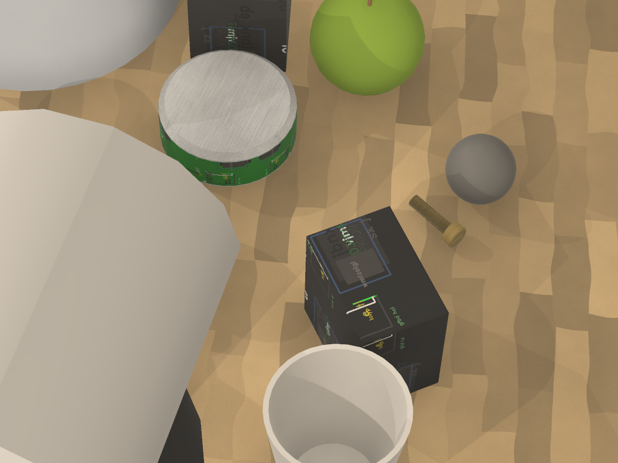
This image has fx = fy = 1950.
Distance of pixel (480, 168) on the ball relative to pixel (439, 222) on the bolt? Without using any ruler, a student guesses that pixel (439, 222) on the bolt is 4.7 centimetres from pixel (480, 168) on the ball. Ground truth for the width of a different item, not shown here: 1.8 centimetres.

Somewhere around 4.2 centimetres.

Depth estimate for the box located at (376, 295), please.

The depth is 106.5 centimetres.

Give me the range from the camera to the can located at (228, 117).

The depth is 118.5 centimetres.

